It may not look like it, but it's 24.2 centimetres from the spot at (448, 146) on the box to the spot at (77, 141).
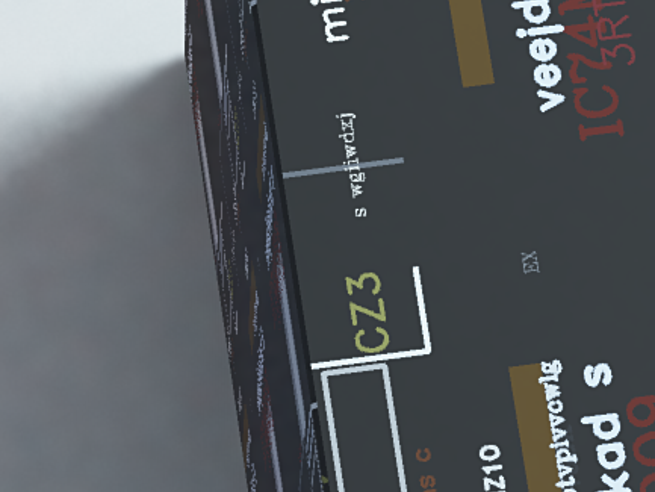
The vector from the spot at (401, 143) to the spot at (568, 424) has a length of 5.2 centimetres.
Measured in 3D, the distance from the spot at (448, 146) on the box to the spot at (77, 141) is 24.2 centimetres.
